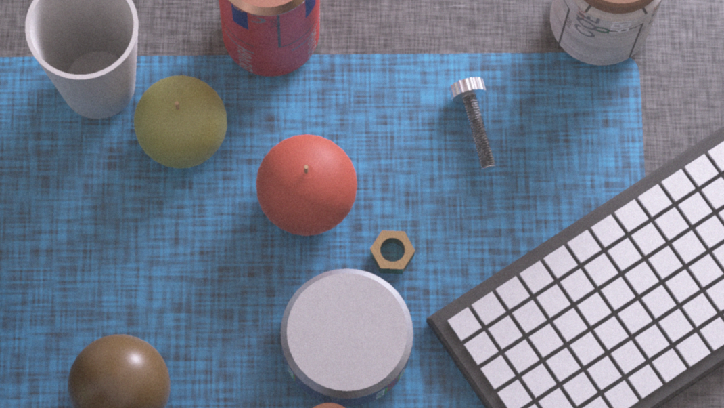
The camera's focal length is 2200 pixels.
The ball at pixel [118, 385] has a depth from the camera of 4.5 ft.
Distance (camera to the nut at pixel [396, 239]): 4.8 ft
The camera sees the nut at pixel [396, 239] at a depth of 4.8 ft.
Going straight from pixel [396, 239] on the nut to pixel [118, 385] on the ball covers 0.7 ft.
